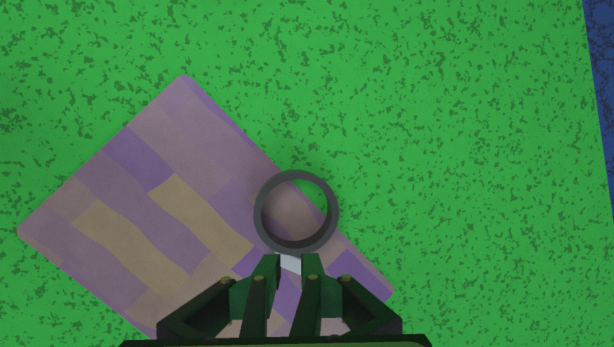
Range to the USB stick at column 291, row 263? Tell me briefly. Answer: About 315 mm from the camera.
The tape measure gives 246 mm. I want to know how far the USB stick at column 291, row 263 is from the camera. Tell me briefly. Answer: 246 mm, going by the figure you gave.
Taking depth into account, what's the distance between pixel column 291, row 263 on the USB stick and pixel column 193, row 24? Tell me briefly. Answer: Straight line: 215 mm.
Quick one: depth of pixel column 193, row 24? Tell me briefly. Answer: 220 mm.
